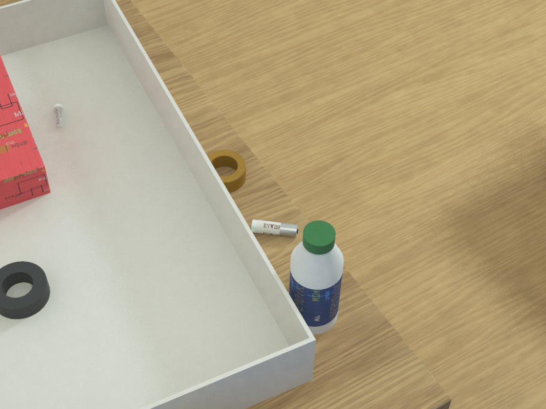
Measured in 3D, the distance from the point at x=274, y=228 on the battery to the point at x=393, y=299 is 89.4 cm.
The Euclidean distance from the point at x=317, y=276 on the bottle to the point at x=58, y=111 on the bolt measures 44 cm.
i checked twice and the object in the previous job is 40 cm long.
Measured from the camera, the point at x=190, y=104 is 112.7 cm away.
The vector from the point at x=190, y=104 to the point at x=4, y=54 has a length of 26.5 cm.
